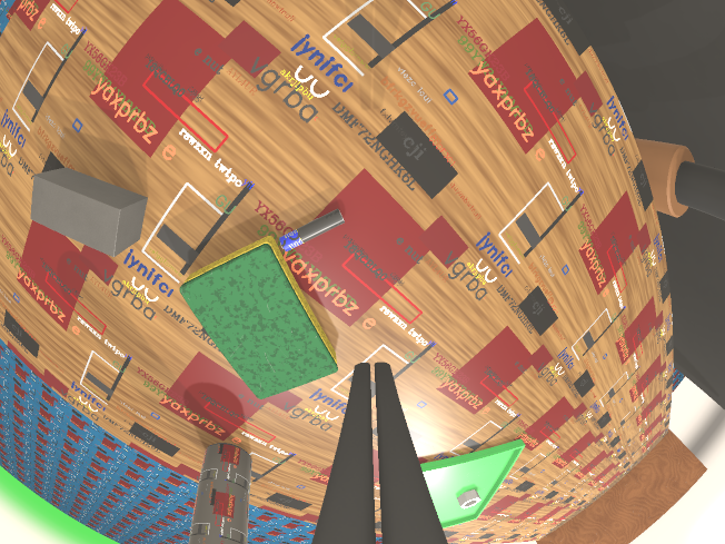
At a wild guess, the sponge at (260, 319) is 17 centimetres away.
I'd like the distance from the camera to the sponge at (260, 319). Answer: around 20.7 centimetres
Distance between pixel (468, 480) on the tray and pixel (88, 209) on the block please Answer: around 53.3 centimetres
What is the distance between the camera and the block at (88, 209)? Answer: around 14.4 centimetres
